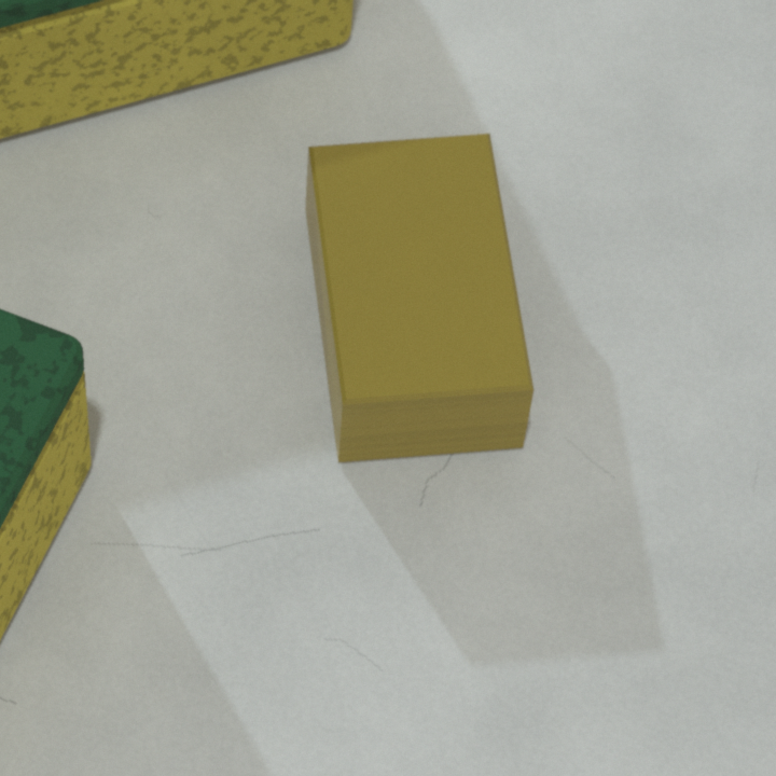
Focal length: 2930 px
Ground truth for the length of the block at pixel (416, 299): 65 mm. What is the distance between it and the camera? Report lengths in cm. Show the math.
Actual size = 6.5 cm (as stated)
Edges: (398, 140), (439, 453)
Size in the image = √((439 − 398)² + (453 − 140)²) = 316 px
Depth = focal length × actual size / size in the image = 2930 × 6.5 / 316 = 60.3 cm
